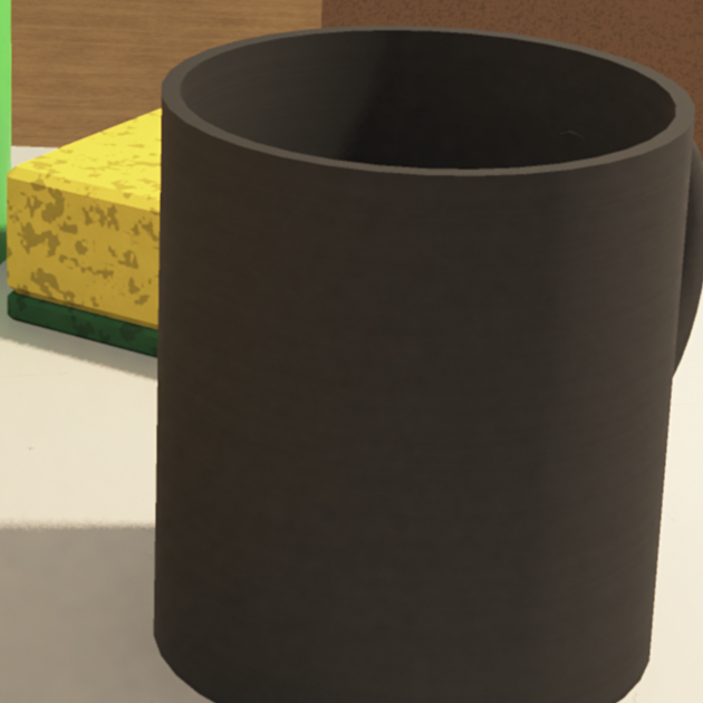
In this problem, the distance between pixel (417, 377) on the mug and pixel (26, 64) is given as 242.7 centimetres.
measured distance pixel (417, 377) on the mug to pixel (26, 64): 242.7 centimetres
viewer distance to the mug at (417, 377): 37.9 centimetres
